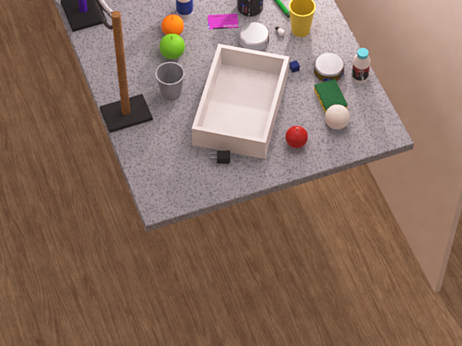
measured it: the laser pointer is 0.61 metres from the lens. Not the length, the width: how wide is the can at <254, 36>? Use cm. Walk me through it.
Distance ~ 377.4 cm
Endpoints: (239, 36), (268, 36)
Apparent size = 268 - 239 = 29 px
Focal length ~ 1340 px
Actual size = distance * apparent size / focal length = 377.4 * 29 / 1340 = 8.2 cm
